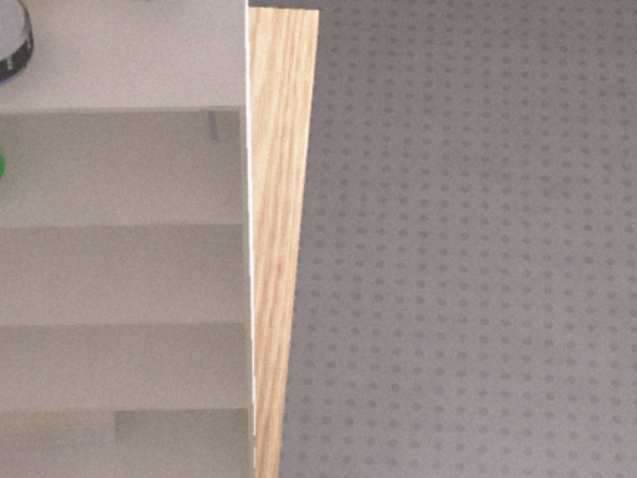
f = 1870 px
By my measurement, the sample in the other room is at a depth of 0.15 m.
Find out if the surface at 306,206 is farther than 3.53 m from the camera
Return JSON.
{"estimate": false}
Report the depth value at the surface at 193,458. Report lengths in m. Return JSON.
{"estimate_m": 1.85}
